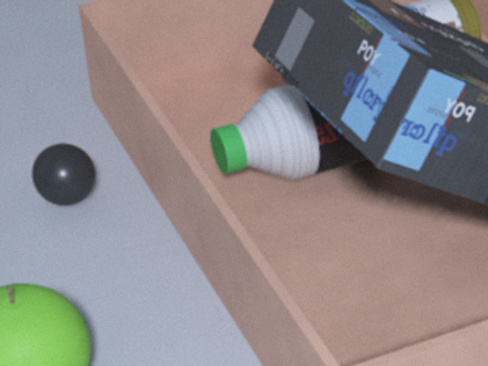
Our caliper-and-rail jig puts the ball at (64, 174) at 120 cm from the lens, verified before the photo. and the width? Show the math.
Distance from the camera = 120.0 cm, as given
Opposite edges: (31, 174), (95, 174)
Apparent span = 95 − 31 = 64 px
Focal length ≈ 1380 px
Real span = distance from the camera × apparent span ÷ focal length = 120.0 × 64 ÷ 1380 = 5.6 cm
